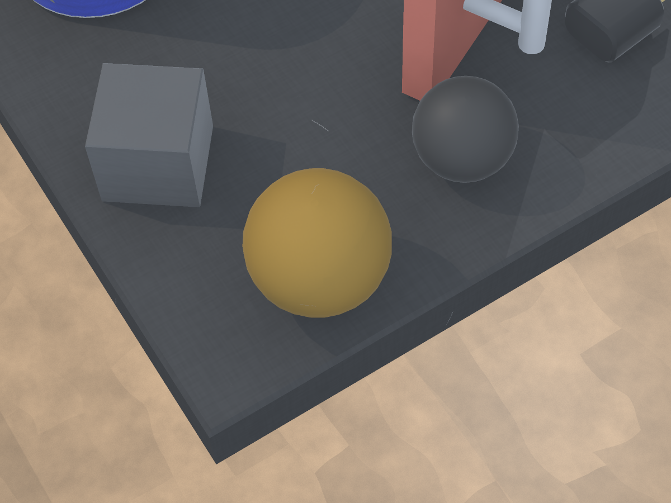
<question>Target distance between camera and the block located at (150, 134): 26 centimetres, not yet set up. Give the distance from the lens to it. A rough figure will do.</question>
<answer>about 56 centimetres</answer>
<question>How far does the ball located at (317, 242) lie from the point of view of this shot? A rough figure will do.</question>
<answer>about 52 centimetres</answer>
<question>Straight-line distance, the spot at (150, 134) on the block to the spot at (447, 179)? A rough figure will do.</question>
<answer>about 12 centimetres</answer>
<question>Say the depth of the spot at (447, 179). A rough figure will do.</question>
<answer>about 58 centimetres</answer>
